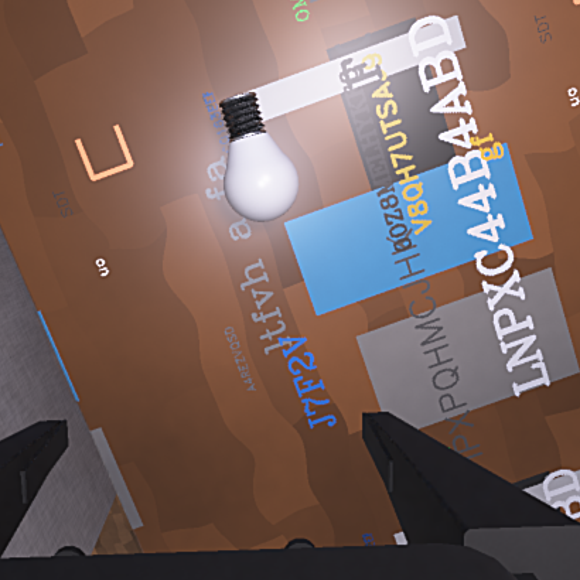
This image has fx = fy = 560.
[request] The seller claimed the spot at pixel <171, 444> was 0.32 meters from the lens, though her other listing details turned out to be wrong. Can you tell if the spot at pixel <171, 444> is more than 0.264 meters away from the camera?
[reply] yes
